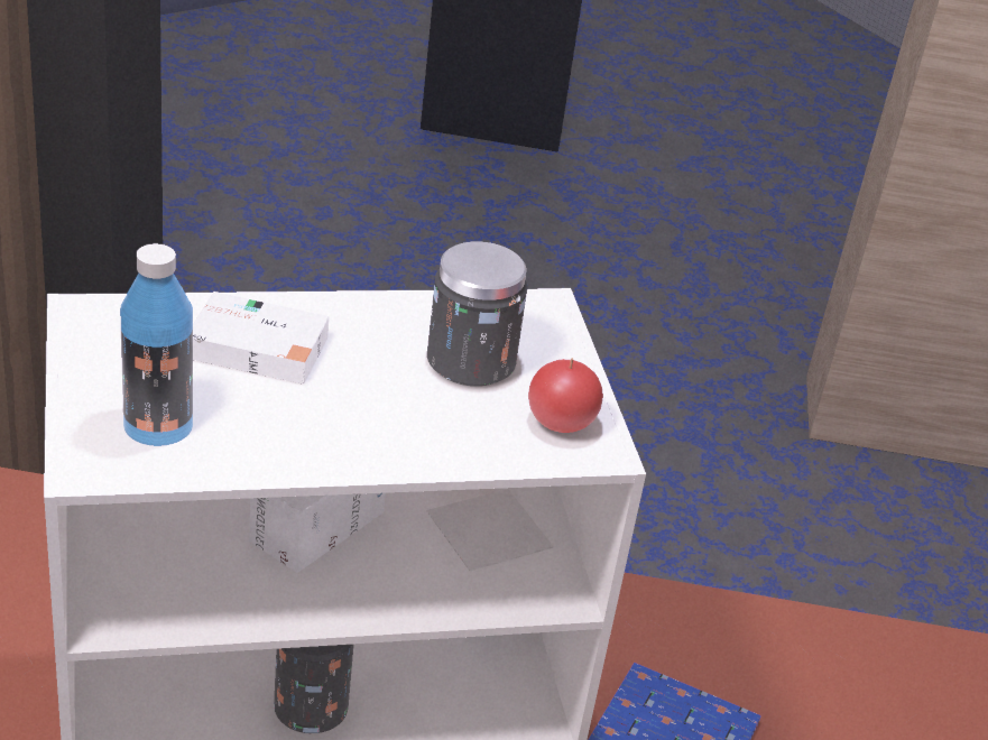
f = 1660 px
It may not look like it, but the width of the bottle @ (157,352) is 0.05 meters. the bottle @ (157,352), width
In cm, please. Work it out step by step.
Actual size ≈ 5.0 cm (given)
So the width is 5.0 cm.
